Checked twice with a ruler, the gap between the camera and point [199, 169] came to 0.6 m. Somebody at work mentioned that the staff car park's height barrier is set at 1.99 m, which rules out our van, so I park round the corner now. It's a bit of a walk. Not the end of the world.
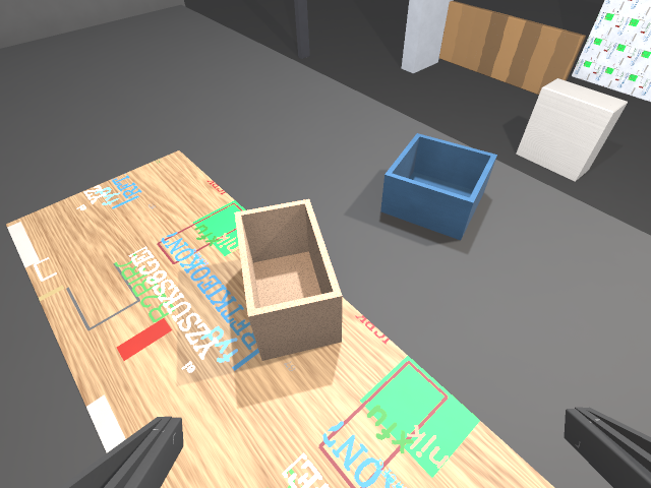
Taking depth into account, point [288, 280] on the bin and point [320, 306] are 0.11 m apart.
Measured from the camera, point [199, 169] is 0.6 m away.
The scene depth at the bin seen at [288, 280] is 0.44 m.
